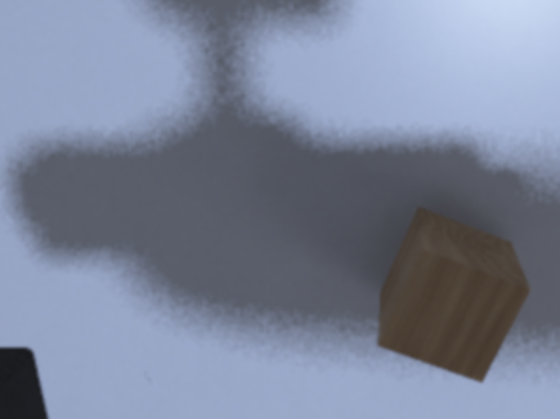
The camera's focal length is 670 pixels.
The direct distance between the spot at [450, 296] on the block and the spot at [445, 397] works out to 0.072 m.
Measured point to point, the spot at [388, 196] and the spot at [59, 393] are 0.149 m apart.
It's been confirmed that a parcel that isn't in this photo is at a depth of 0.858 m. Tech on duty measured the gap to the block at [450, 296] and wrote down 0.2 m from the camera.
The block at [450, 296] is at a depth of 0.2 m.
